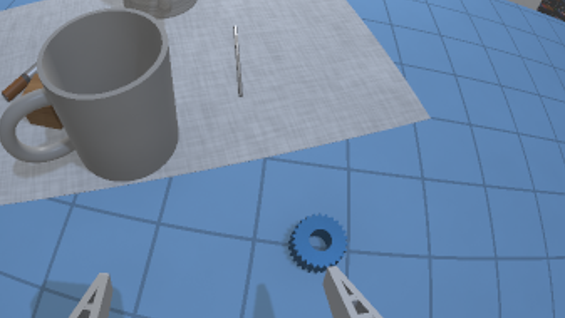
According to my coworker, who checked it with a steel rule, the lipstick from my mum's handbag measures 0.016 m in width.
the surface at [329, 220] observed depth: 0.211 m
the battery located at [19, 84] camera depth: 0.227 m
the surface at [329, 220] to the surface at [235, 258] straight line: 0.056 m
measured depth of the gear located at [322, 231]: 0.21 m
